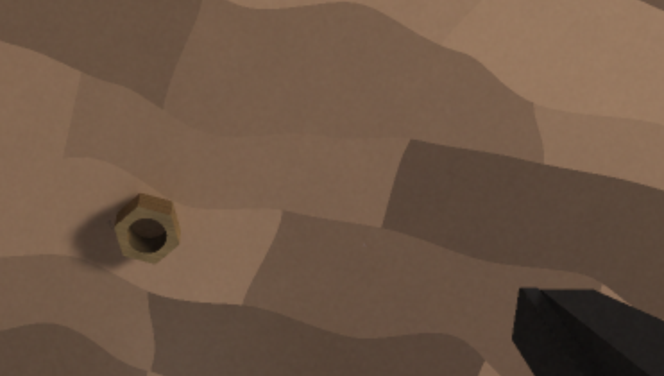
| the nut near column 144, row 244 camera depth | 7.6 inches |
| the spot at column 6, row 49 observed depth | 6.8 inches |
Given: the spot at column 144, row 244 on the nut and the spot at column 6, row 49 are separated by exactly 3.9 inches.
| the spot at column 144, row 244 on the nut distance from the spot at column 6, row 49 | 3.9 inches |
